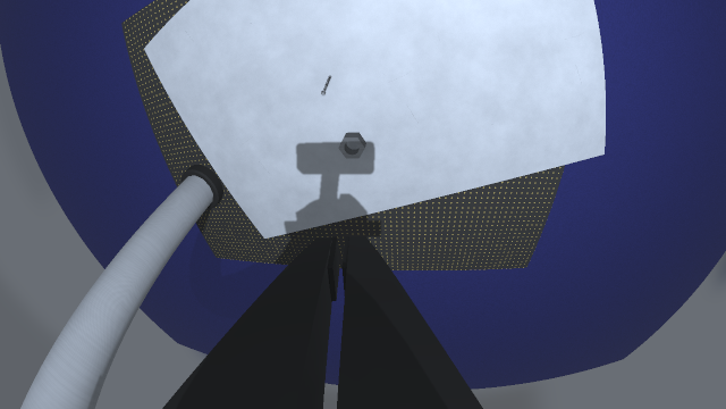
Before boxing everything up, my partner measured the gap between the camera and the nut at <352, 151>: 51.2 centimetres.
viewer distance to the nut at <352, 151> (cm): 51.2
